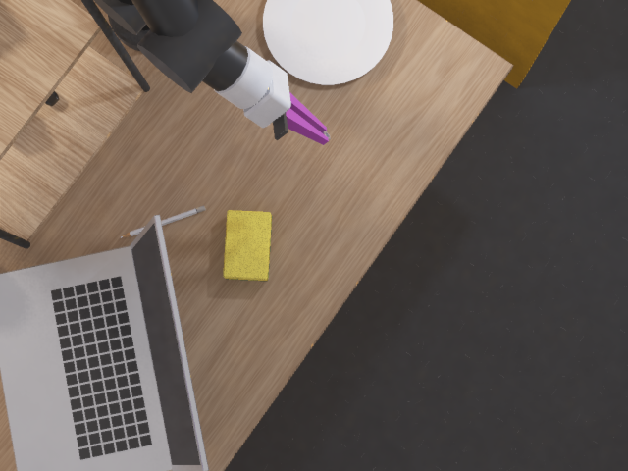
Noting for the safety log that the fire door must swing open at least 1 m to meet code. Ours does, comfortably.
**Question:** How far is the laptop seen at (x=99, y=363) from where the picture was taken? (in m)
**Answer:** 1.63 m.

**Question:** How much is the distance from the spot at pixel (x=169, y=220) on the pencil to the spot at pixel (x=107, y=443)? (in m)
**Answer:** 0.35 m.

